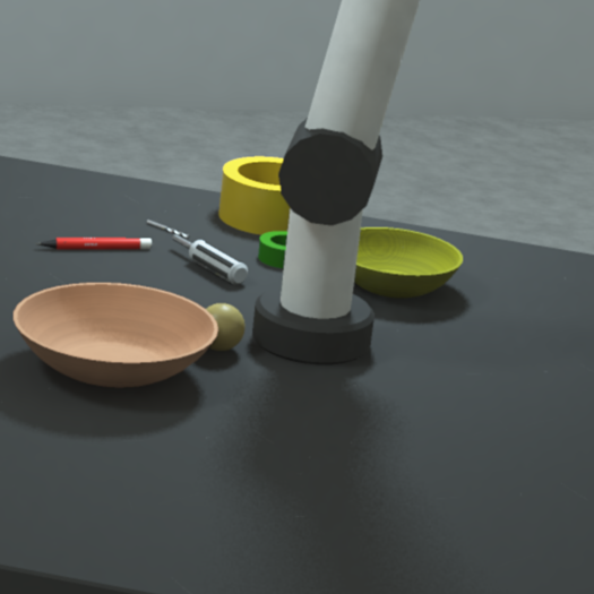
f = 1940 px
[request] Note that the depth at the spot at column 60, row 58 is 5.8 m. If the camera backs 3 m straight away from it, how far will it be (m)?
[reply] 8.8 m
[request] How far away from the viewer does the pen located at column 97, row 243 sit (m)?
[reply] 2.15 m
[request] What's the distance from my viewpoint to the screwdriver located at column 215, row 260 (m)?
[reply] 2.11 m
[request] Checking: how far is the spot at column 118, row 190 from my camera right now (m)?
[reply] 2.35 m
